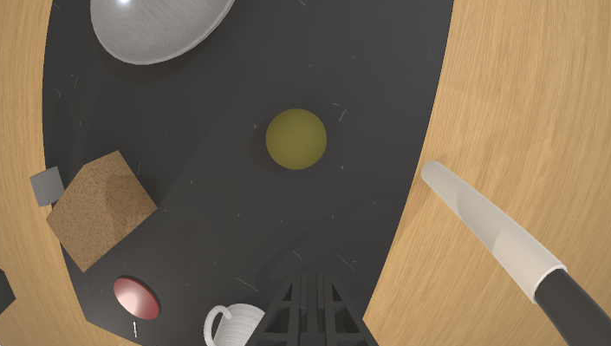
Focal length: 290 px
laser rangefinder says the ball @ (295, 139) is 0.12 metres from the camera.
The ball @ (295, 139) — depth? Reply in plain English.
0.12 metres from the camera.
